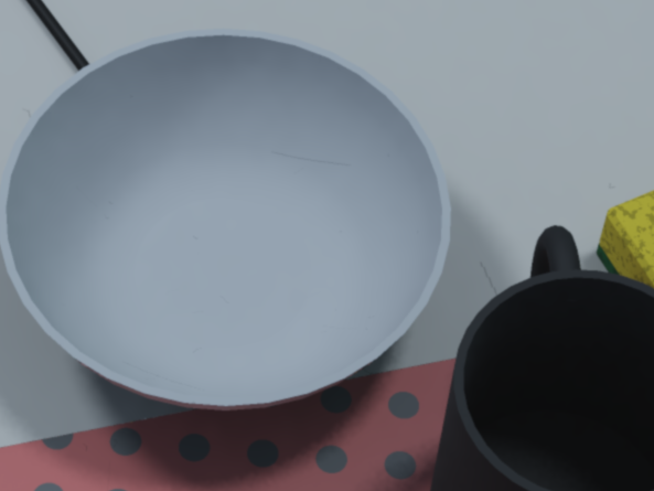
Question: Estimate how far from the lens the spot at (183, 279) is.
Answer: 831 mm

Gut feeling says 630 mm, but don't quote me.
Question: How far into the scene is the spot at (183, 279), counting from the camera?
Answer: 831 mm

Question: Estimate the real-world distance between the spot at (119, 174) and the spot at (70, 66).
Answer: 63 mm

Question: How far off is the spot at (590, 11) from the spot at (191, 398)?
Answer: 256 mm

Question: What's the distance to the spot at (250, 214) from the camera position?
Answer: 848 mm

